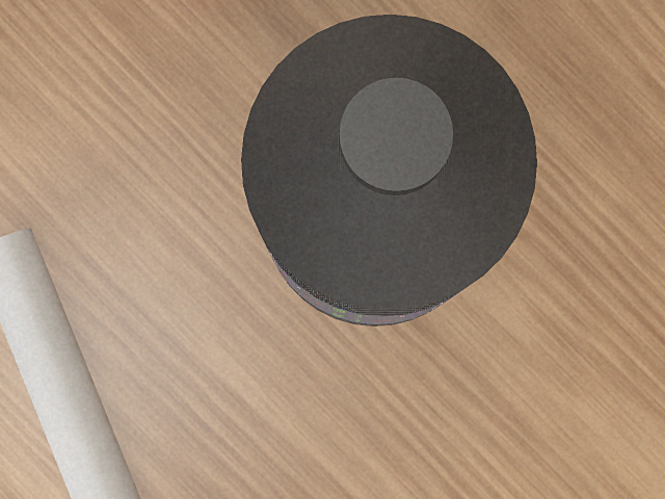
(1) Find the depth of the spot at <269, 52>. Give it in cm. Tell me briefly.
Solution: The camera is 93.6 centimeters from the spot at <269, 52>.
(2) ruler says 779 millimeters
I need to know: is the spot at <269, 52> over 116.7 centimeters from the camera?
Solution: No
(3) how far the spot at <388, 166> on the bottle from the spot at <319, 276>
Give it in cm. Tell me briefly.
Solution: It comes to 6.5 centimeters.
